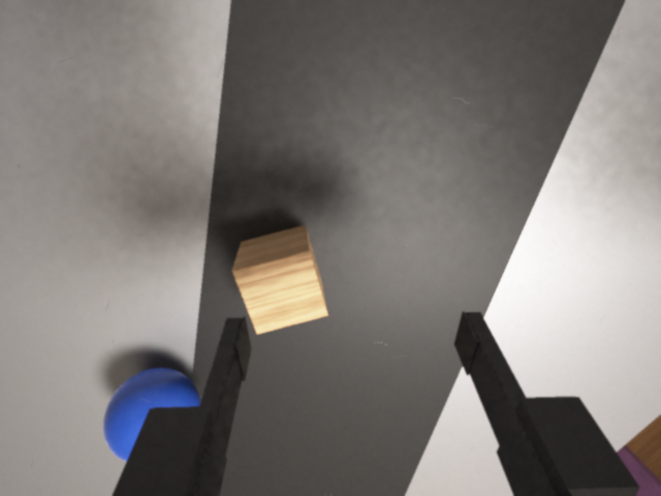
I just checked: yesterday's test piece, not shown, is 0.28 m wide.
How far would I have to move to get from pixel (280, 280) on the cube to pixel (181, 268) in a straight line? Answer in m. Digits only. 0.077
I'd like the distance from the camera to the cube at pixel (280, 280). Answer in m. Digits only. 0.191
